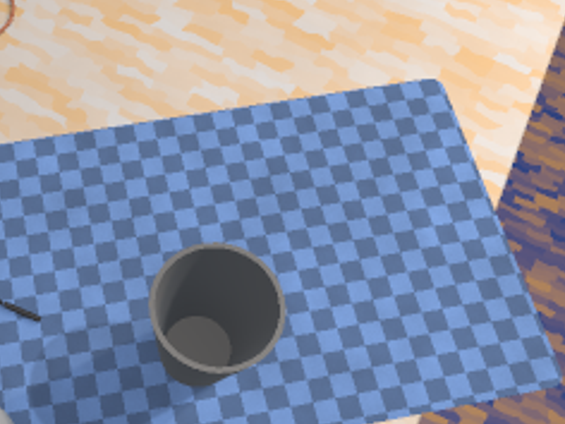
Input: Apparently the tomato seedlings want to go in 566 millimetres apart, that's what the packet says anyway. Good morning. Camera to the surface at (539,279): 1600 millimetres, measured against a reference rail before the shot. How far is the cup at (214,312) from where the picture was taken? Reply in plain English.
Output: The camera is 426 millimetres from the cup at (214,312).
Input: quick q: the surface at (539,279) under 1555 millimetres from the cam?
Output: Nope.
